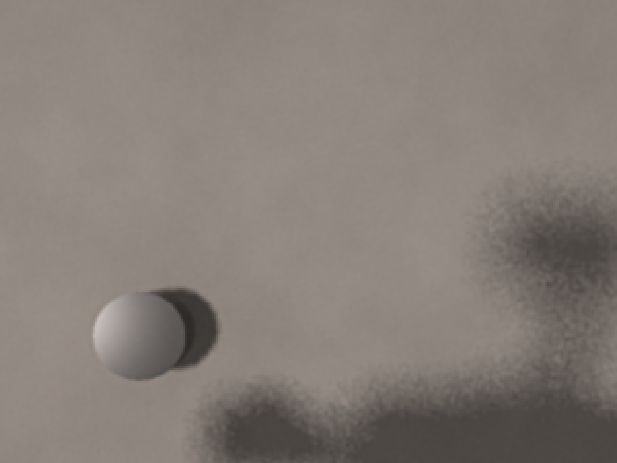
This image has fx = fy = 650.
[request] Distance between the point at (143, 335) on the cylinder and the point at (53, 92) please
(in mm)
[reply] 93
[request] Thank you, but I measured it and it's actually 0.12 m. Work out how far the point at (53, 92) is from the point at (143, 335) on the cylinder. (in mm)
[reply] 120
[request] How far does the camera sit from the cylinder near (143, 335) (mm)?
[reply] 270
